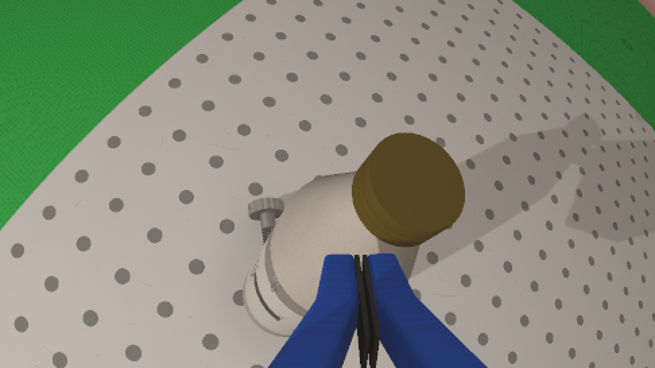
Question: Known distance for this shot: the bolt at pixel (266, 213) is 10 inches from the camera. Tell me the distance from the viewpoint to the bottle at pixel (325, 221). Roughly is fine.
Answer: Approximately 5 inches.

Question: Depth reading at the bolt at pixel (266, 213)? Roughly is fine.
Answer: 10 inches.

